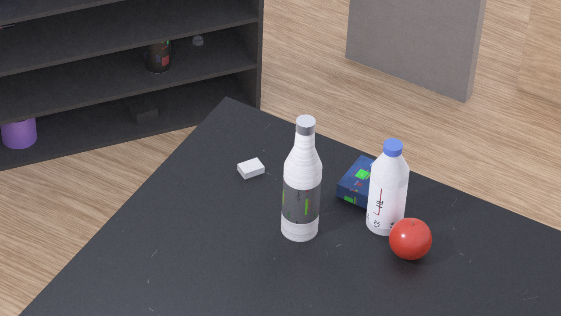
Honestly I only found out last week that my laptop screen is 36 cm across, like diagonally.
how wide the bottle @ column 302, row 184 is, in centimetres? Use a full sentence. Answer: The bottle @ column 302, row 184 measures 6 cm across.
